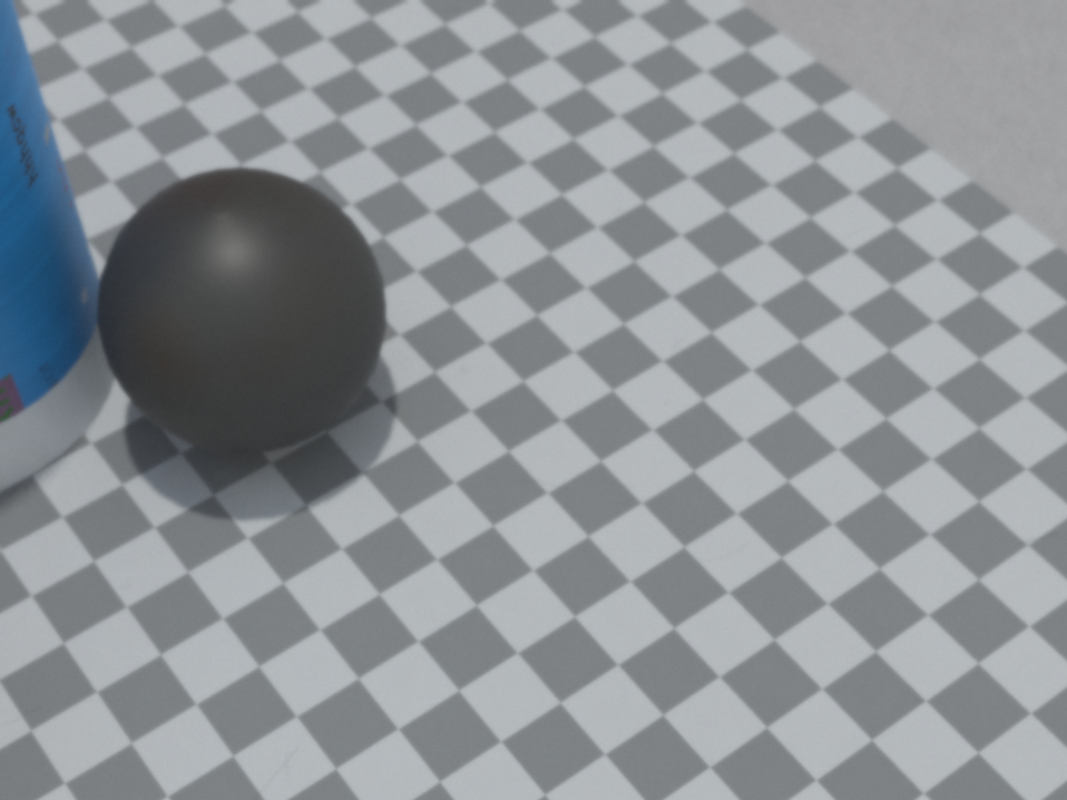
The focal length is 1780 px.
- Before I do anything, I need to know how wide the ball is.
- That'd be about 5 centimetres.
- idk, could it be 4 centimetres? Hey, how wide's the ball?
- 5 centimetres wide.
